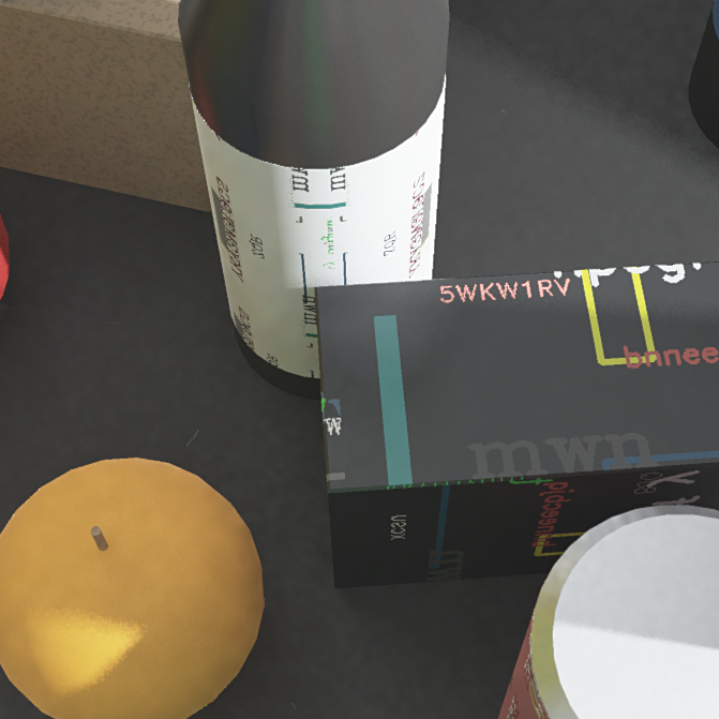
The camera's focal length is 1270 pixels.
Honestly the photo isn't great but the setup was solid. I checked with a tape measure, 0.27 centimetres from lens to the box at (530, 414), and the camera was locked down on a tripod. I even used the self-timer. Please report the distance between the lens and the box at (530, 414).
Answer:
That 0.27 centimetres doesn't fit this picture. I'd estimate 33.7 centimetres.
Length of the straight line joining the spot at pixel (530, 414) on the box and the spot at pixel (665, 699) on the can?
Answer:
10.5 centimetres
